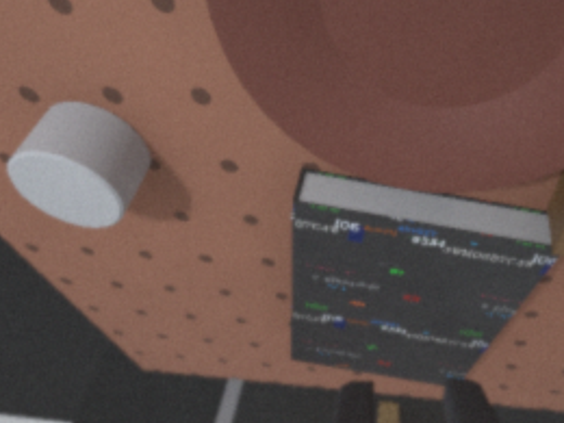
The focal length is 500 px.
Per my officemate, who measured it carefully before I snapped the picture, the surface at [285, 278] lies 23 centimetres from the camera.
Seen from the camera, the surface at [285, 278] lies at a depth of 23 centimetres.
